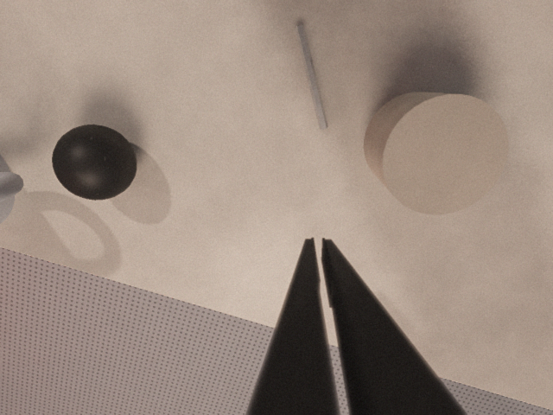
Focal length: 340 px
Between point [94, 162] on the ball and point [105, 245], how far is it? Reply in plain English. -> Straight-line distance, point [94, 162] on the ball to point [105, 245]: 3 in.
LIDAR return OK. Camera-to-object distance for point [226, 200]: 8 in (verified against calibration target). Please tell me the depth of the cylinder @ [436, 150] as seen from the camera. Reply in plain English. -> The depth of the cylinder @ [436, 150] is 6 in.
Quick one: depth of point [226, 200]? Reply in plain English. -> The distance from the camera to point [226, 200] is 8 in.
